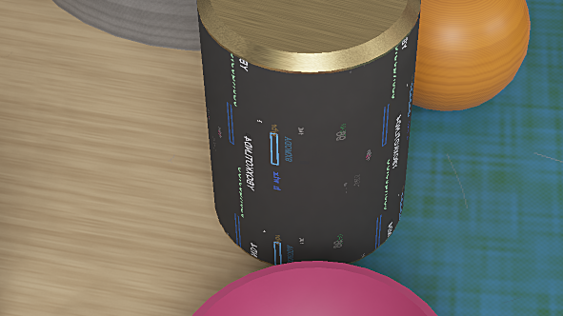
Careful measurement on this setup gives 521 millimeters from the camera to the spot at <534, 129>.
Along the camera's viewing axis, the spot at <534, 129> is 521 millimeters out.
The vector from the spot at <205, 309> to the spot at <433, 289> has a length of 92 millimeters.
